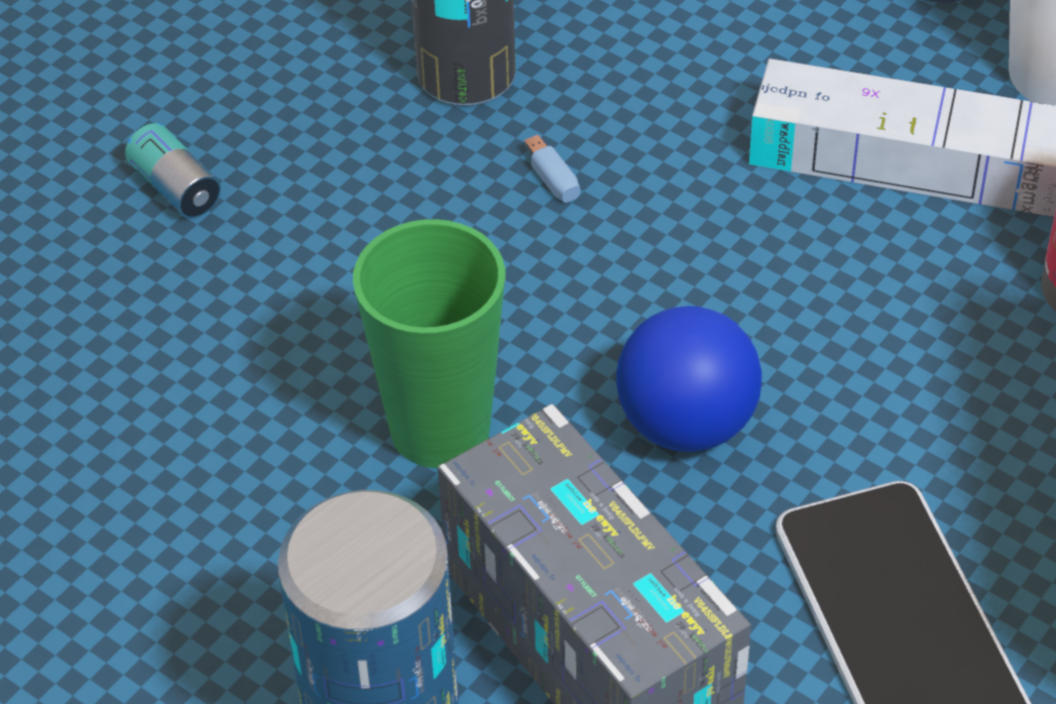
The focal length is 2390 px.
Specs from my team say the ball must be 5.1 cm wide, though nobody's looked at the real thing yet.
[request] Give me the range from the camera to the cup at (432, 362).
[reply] 104.2 cm.
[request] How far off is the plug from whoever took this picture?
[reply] 122.3 cm.
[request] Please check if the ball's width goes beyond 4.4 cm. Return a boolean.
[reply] True
